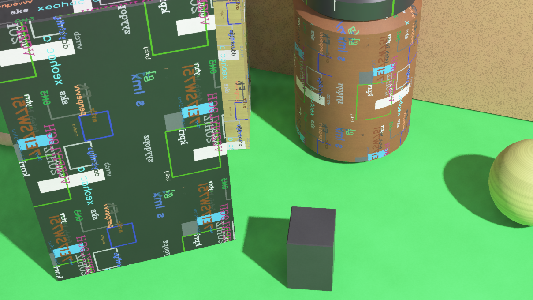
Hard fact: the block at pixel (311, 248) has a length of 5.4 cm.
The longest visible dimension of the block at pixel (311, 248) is 5.4 cm.
